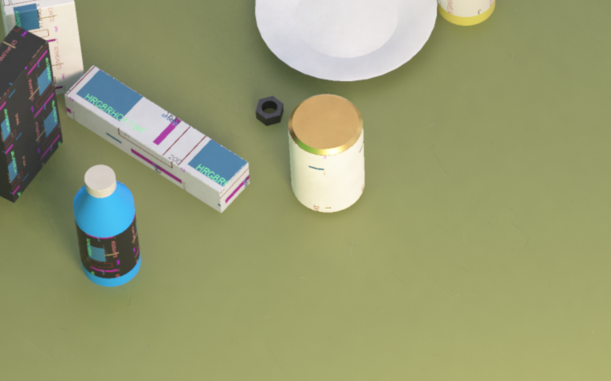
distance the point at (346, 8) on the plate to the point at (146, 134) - 27 cm
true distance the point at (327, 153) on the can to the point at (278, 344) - 19 cm
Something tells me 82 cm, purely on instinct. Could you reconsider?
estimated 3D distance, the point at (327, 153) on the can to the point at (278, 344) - 19 cm
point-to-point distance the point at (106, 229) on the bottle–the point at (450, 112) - 41 cm
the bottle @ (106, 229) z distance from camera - 364 cm
